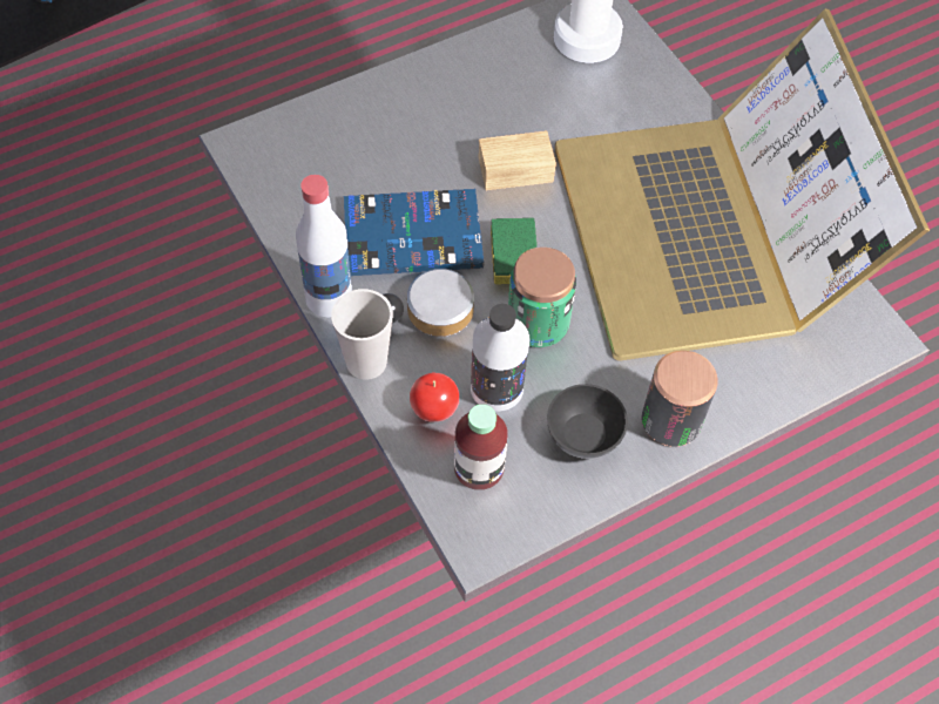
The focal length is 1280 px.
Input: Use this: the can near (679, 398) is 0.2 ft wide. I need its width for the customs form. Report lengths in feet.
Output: 0.2
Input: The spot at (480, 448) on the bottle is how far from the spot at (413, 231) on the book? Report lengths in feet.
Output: 1.1
